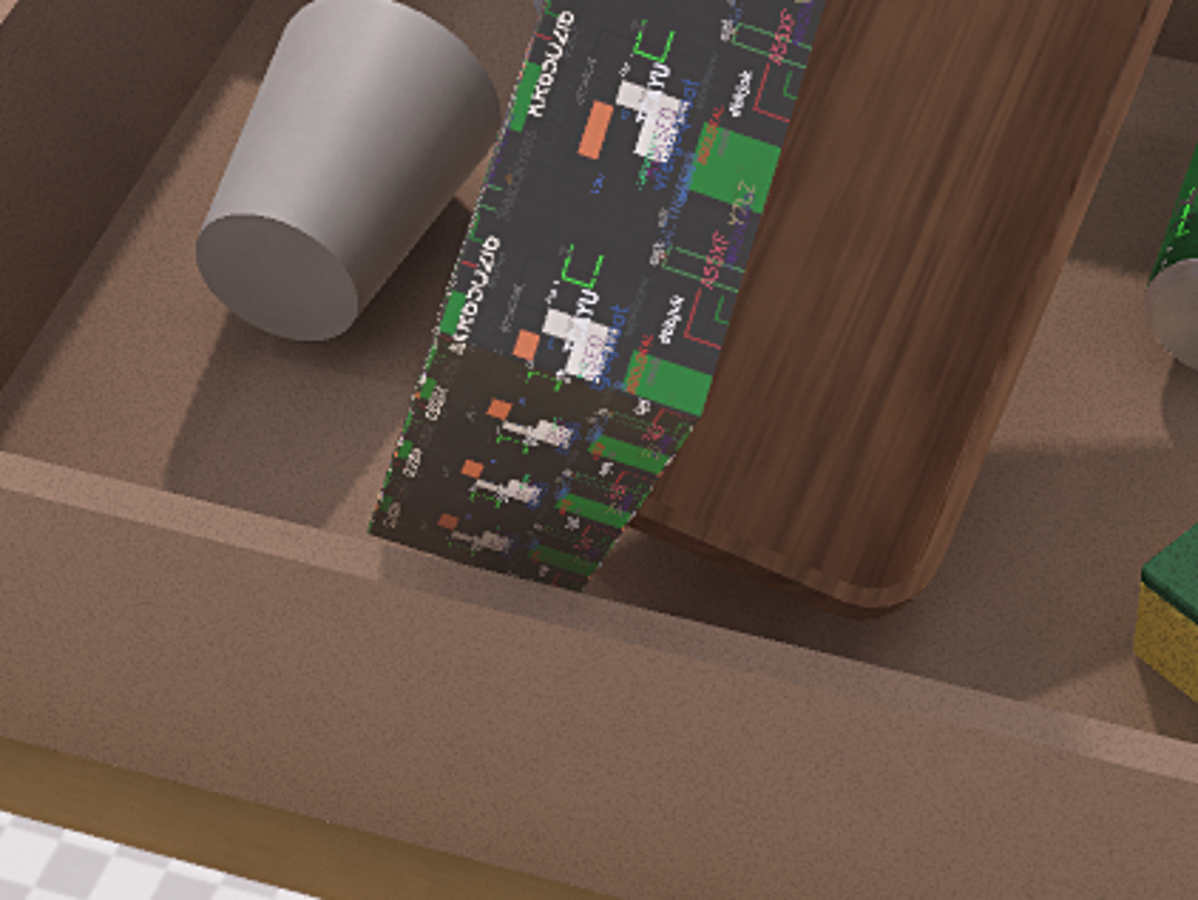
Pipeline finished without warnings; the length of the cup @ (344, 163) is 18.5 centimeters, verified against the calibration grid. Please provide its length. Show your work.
Actual span = 18.5 cm, as given
No estimate is needed, so the answer is 18.5 cm.
